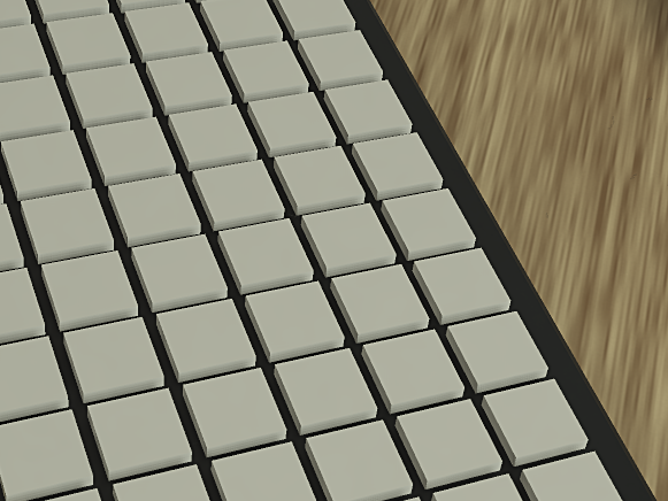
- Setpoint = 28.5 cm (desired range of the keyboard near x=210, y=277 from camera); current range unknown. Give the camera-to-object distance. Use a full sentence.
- The keyboard near x=210, y=277 sits 35.4 cm from the camera.
